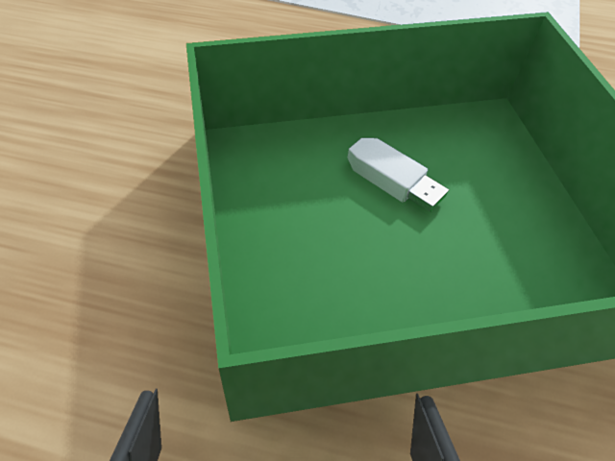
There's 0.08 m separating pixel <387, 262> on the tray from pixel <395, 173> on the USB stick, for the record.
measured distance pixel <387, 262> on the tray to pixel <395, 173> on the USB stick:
0.08 m
